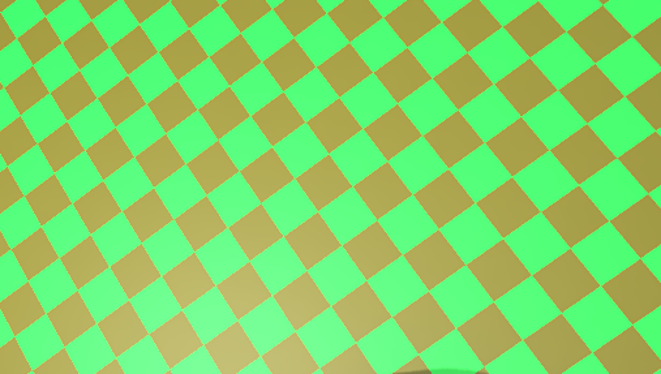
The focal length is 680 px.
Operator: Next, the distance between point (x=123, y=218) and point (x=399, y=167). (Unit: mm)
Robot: 207 millimetres
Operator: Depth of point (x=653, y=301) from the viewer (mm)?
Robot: 424 millimetres
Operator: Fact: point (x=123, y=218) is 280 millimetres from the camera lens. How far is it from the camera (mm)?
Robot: 280 millimetres
